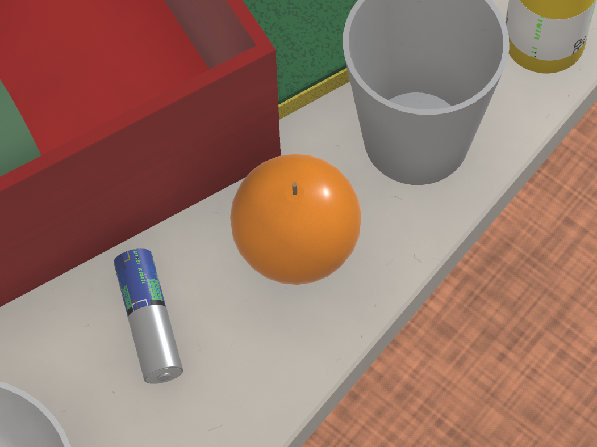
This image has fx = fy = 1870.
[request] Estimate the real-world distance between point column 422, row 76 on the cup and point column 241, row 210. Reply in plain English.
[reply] A straight line from point column 422, row 76 on the cup to point column 241, row 210 would be 14.1 centimeters long.
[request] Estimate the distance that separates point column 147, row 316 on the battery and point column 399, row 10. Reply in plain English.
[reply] The distance from point column 147, row 316 on the battery to point column 399, row 10 is 20.8 centimeters.
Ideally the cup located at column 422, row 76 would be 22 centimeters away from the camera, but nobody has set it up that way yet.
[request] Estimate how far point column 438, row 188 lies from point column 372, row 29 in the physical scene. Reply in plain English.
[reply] Straight-line distance, point column 372, row 29 to point column 438, row 188: 10.2 centimeters.
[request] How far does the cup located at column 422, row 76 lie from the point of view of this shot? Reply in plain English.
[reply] Seen from the camera, the cup located at column 422, row 76 lies at a depth of 103.8 centimeters.
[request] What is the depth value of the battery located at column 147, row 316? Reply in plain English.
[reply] The range from the camera to the battery located at column 147, row 316 is 97.8 centimeters.
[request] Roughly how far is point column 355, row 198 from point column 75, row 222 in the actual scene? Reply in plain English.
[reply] Measured point to point, point column 355, row 198 and point column 75, row 222 are 14.6 centimeters apart.
